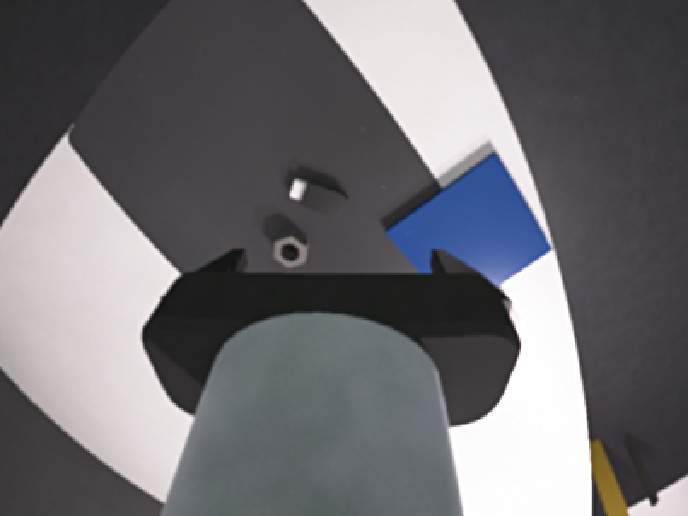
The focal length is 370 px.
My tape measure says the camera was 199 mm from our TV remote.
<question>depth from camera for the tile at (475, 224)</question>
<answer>282 mm</answer>
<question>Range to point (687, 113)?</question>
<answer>709 mm</answer>
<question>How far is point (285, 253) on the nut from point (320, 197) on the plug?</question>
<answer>61 mm</answer>
